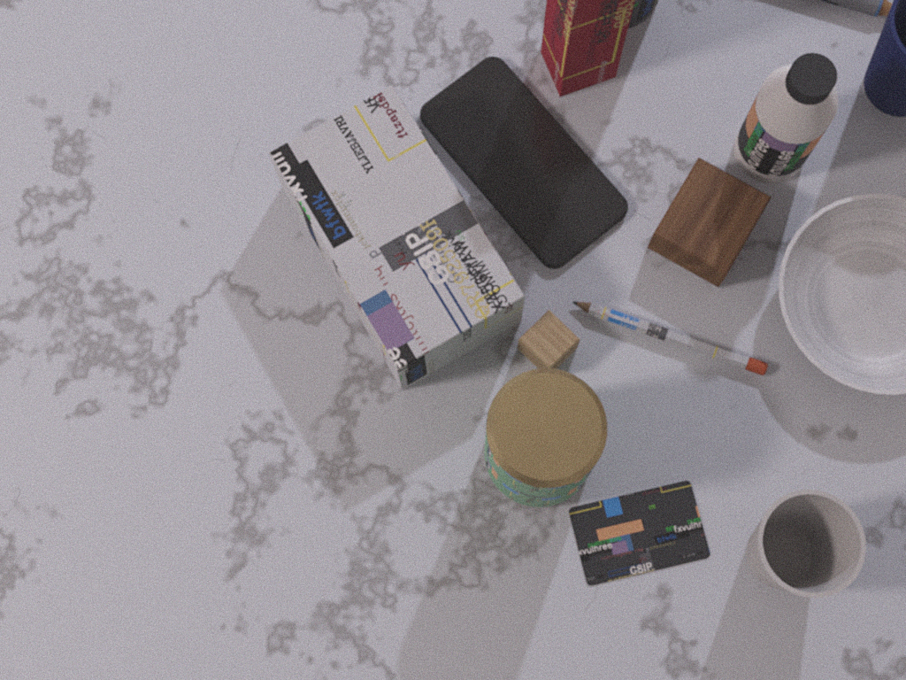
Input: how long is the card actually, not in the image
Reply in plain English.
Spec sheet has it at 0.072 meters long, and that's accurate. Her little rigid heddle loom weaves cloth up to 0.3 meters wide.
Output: The span of the card along its longest direction is 0.072 meters.
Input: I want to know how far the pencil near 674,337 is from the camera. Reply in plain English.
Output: The z-distance from the camera to the pencil near 674,337 is 0.776 meters.
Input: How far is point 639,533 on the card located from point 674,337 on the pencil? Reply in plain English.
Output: A straight line from point 639,533 on the card to point 674,337 on the pencil would be 0.116 meters long.
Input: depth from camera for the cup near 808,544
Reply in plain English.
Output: The z-distance from the camera to the cup near 808,544 is 0.751 meters.
